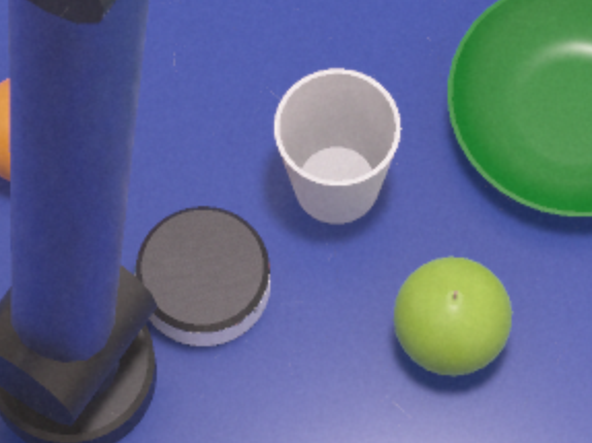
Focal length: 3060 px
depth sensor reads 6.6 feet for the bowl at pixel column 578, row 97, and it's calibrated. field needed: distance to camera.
6.6 feet
